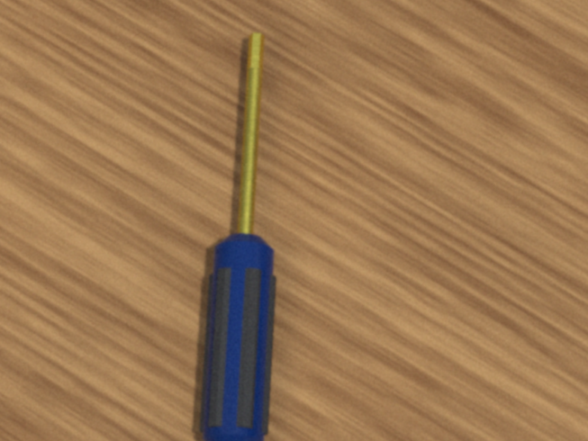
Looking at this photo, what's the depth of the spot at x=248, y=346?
19.5 inches

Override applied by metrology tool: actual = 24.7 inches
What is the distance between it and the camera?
24.7 inches

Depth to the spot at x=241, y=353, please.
24.7 inches

